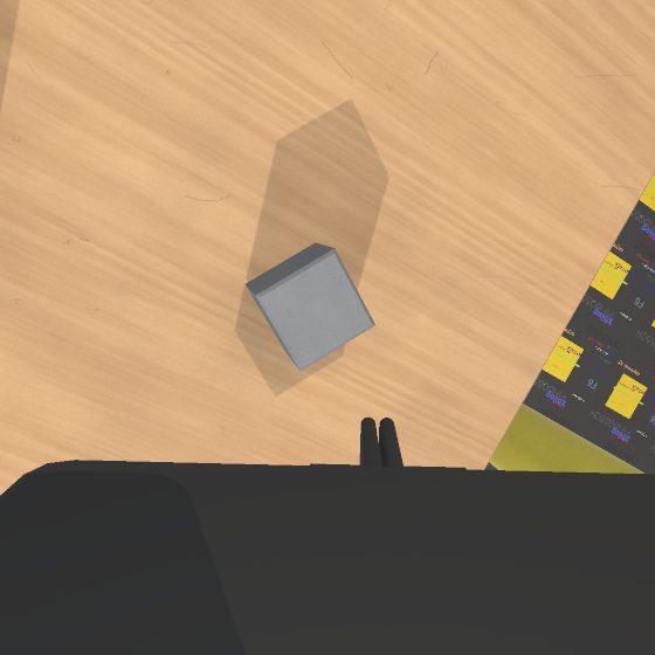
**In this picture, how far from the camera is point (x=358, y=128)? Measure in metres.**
The distance from the camera to point (x=358, y=128) is 0.217 m.

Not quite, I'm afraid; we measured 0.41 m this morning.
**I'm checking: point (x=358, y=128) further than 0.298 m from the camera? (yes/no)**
Yes.

